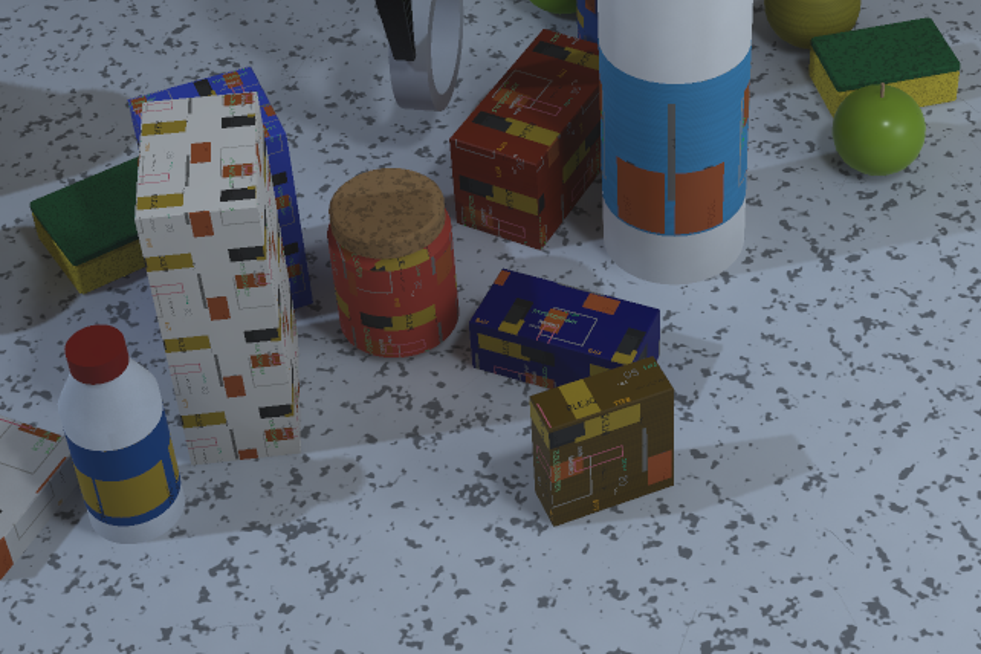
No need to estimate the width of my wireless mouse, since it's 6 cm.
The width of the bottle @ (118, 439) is 5 cm.
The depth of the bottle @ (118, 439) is 102.5 cm.
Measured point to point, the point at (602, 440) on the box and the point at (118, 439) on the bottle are 24.9 cm apart.
